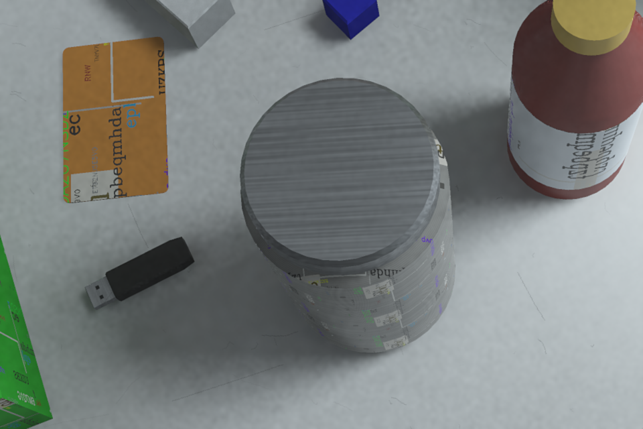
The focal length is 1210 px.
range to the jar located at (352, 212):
42.8 centimeters
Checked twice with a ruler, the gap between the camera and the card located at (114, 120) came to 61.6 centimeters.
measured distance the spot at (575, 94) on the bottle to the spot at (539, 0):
15 centimeters
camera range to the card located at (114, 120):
61.6 centimeters
